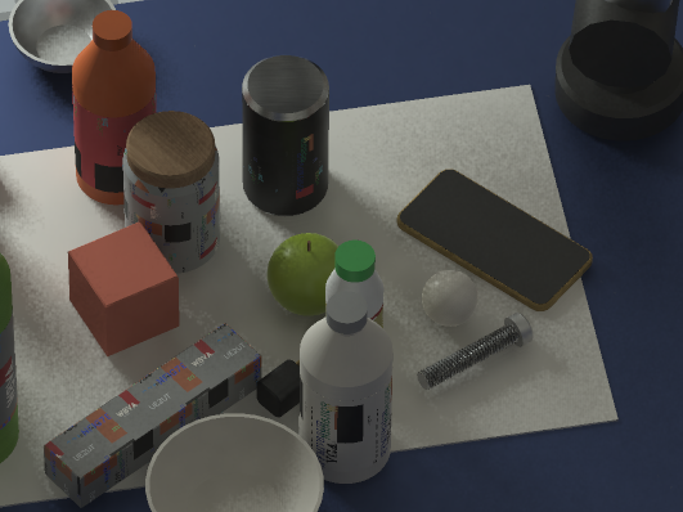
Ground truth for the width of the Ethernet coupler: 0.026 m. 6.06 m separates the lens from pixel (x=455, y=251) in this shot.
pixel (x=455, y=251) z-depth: 6.06 m.
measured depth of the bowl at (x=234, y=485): 5.89 m.
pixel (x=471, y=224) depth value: 6.08 m.
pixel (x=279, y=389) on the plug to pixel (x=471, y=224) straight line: 0.28 m.
